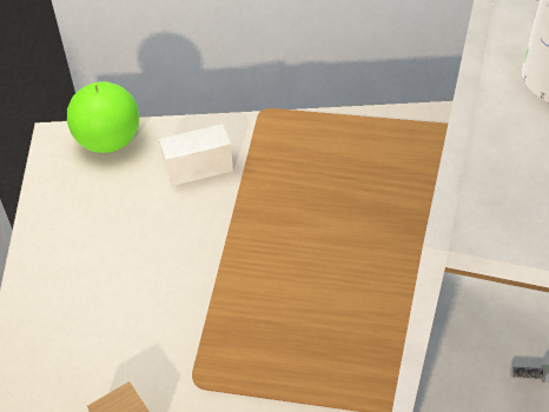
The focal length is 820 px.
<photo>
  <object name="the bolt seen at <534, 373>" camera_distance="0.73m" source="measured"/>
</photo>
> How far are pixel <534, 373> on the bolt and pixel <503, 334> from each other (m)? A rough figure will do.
0.05m.
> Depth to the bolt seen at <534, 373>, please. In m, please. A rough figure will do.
0.73m.
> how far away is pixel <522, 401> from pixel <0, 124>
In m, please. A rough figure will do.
1.75m.
